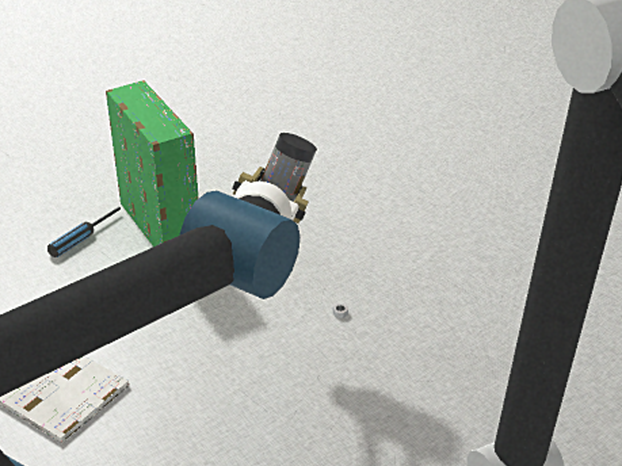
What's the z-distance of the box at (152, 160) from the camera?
151.9 centimeters

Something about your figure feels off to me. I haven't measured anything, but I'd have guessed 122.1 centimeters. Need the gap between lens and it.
151.9 centimeters

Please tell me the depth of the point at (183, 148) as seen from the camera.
152.6 centimeters

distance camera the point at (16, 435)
134.8 centimeters

